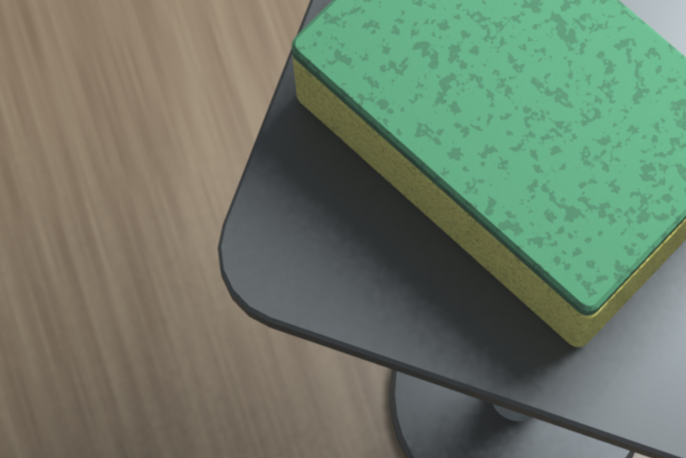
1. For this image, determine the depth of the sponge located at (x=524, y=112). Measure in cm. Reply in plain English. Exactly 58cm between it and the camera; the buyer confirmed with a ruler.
58 cm, as you mentioned.
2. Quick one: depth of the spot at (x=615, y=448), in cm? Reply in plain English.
It's 85.6 cm away.
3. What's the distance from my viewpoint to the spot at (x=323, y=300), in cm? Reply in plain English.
60.5 cm from the camera.
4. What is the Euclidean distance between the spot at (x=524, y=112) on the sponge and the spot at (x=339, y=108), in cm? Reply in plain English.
4.6 cm
